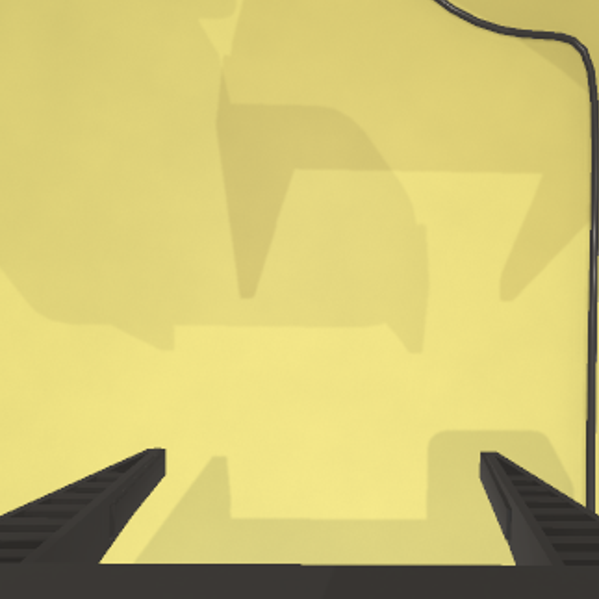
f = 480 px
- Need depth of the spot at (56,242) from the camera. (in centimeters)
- 19.9 centimeters.
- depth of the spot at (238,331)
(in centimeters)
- 18.8 centimeters.
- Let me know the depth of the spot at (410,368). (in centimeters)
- 17.8 centimeters.
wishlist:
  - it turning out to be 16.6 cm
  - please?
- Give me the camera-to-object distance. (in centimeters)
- 17.8 centimeters.
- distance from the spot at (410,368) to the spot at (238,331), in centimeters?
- 6.5 centimeters.
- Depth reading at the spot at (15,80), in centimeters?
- 20.4 centimeters.
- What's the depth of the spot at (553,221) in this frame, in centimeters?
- 17.1 centimeters.
